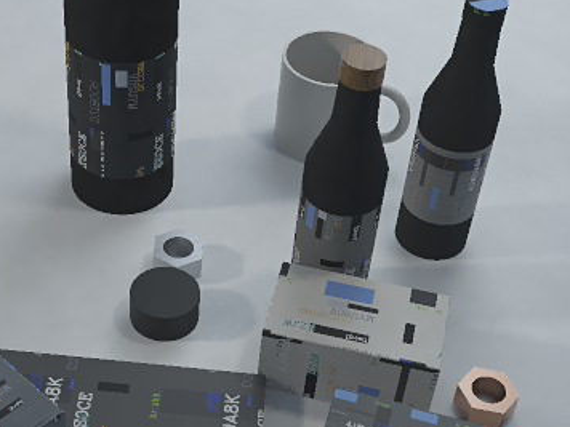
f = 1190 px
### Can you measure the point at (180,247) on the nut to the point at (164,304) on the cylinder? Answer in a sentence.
The straight-line distance between the point at (180,247) on the nut and the point at (164,304) on the cylinder is 8.3 centimetres.

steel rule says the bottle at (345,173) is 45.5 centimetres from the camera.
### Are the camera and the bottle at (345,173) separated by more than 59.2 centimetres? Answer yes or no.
No

